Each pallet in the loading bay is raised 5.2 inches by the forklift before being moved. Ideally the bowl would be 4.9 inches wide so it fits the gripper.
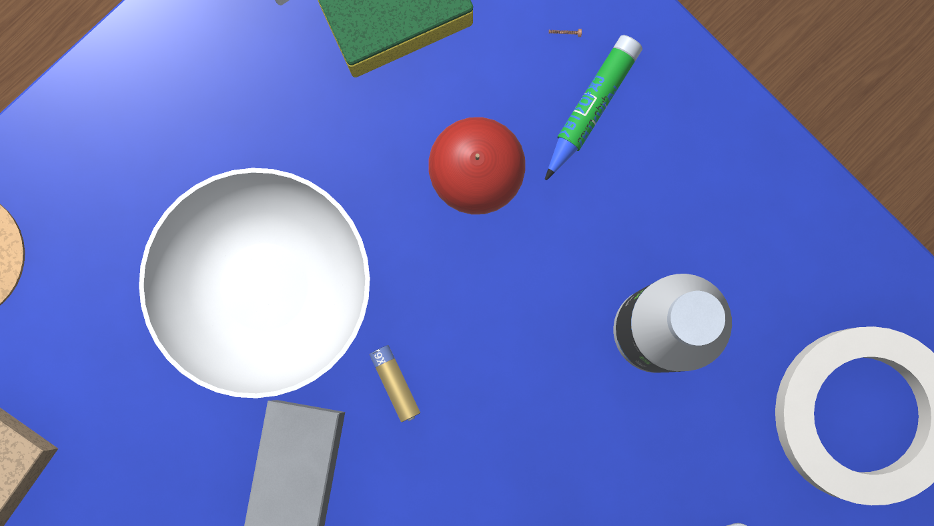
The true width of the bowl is 5.8 inches.
